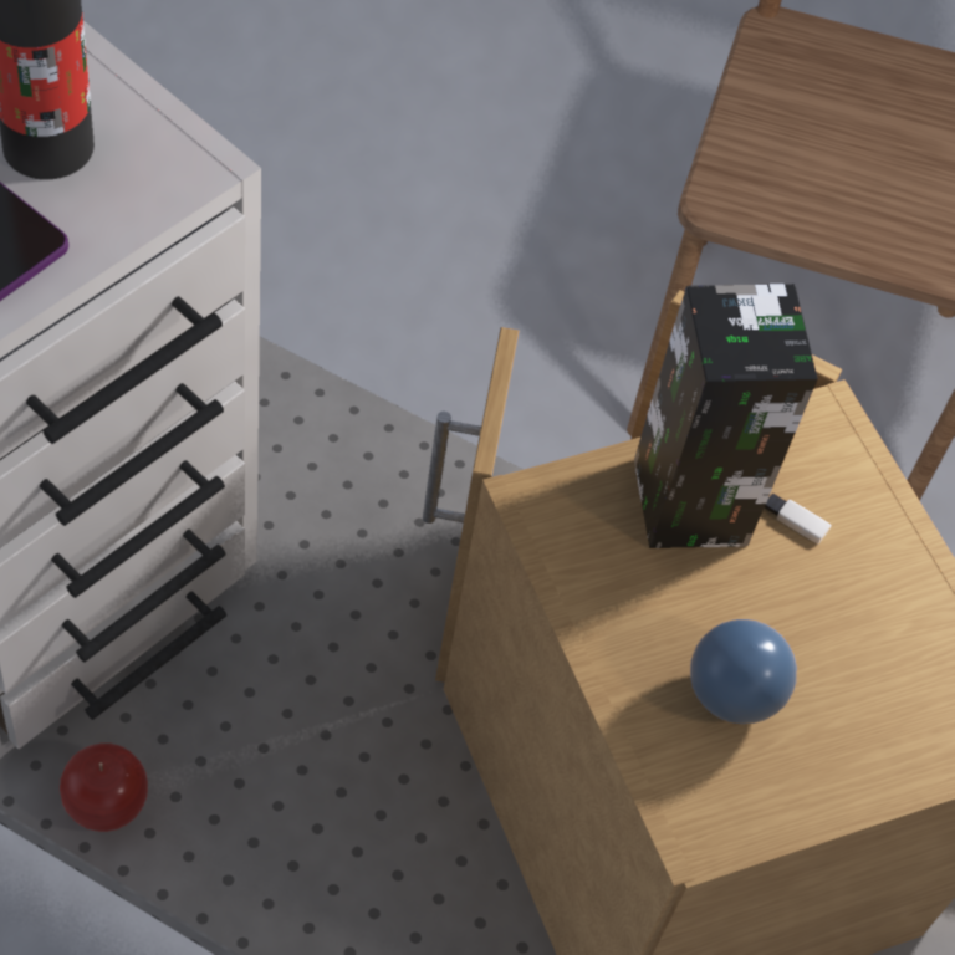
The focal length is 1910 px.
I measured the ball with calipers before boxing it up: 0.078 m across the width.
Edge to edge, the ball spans 0.078 m.
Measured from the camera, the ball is 1.425 m away.
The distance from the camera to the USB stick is 1.58 m.
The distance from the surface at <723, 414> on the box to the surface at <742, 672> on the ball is 0.193 m.
